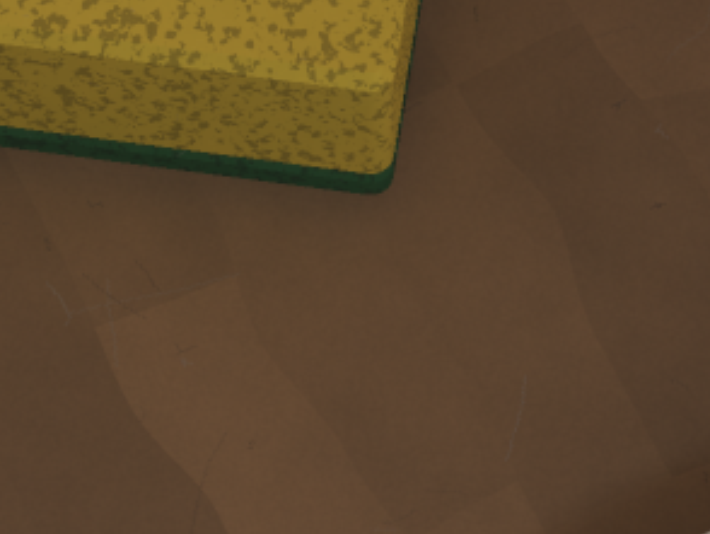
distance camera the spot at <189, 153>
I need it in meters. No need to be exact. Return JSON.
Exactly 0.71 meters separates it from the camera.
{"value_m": 0.71}
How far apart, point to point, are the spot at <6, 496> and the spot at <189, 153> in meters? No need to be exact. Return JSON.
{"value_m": 0.06}
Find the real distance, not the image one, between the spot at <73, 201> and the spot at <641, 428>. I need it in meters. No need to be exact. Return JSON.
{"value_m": 0.09}
